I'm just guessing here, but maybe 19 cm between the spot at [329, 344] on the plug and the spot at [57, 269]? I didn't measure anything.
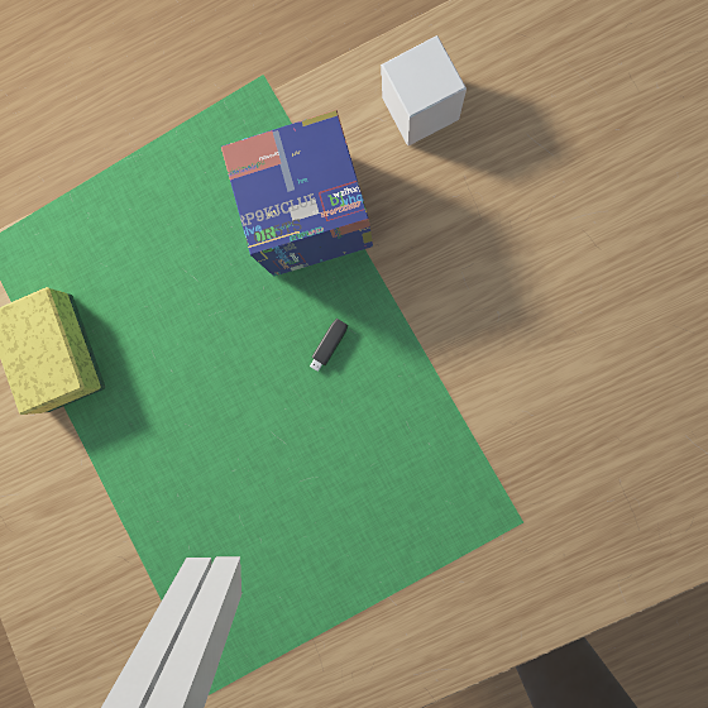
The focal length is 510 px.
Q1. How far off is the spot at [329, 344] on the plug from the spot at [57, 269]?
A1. about 24.5 cm

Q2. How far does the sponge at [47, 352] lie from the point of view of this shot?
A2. about 40 cm

